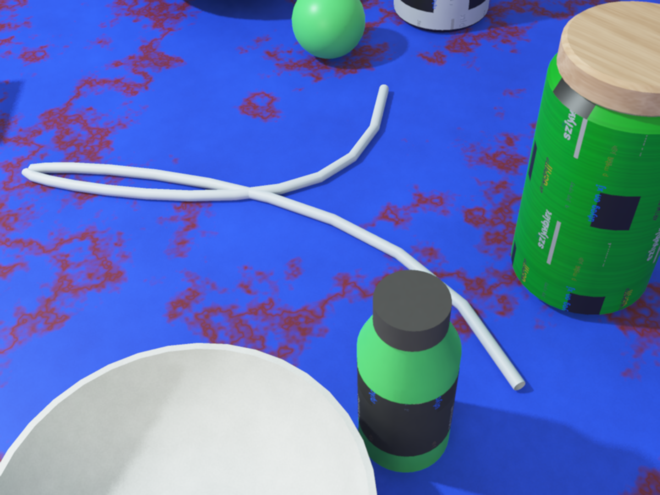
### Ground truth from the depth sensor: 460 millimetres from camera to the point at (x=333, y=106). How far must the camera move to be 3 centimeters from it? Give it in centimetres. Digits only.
43

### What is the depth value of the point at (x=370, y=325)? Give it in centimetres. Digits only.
26.4

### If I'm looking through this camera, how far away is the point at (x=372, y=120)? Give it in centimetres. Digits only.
44.2

